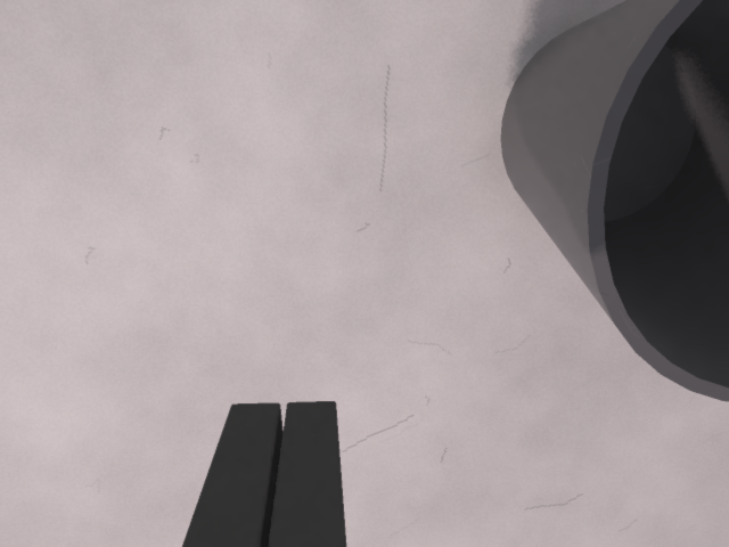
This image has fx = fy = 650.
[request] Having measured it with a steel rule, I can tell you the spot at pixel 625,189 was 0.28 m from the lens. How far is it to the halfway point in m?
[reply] 0.14
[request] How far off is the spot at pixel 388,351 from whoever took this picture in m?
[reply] 0.297
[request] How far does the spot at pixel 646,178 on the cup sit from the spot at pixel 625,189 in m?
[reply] 0.01
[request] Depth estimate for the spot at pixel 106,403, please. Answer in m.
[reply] 0.288
